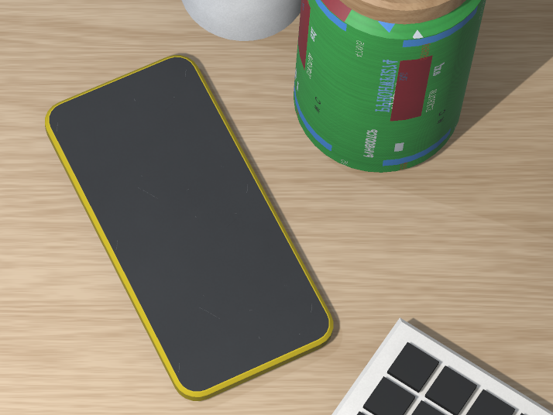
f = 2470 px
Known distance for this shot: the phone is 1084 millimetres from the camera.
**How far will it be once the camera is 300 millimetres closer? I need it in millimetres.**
784

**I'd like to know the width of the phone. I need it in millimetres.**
75

